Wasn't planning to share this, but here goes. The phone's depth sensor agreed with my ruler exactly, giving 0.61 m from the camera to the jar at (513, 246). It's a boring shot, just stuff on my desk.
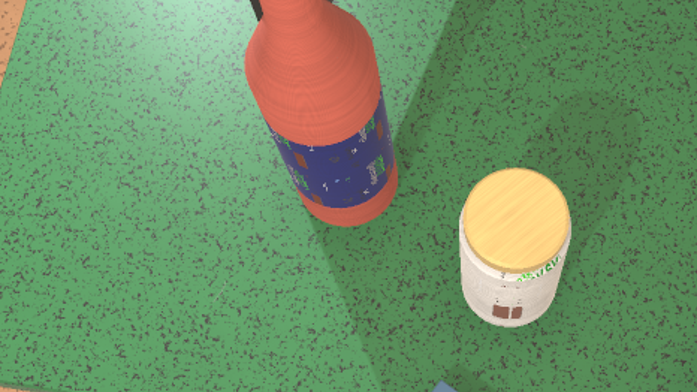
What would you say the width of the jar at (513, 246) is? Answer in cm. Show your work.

Depth = 61.0 cm (your figure)
Endpoints: (459, 247), (567, 247)
Apparent size = 567 − 459 = 108 px
Focal length ≈ 1050 px
True size = depth × apparent size ÷ focal length = 61.0 × 108 ÷ 1050 = 6.3 cm
